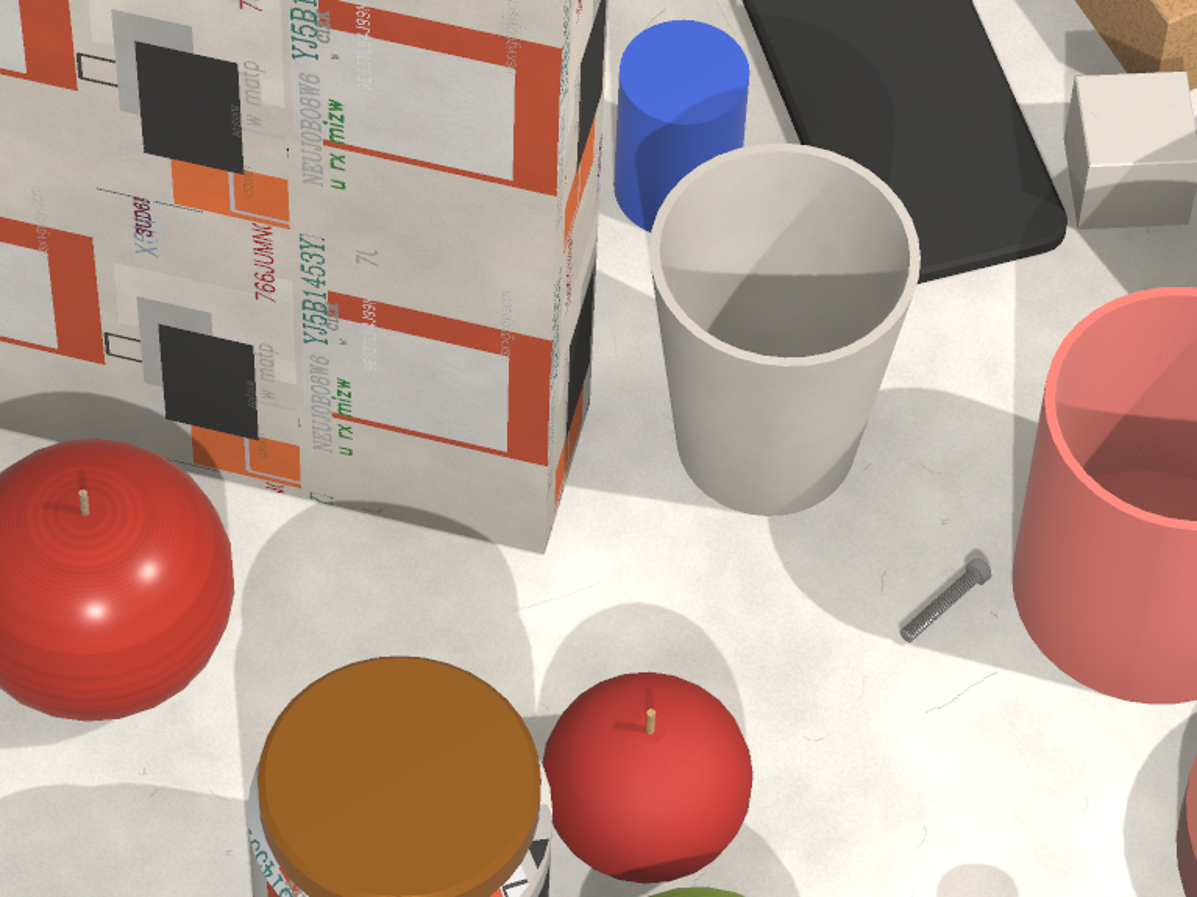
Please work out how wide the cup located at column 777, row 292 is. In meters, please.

0.07 metres

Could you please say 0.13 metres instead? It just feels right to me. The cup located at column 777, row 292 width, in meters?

0.07 metres

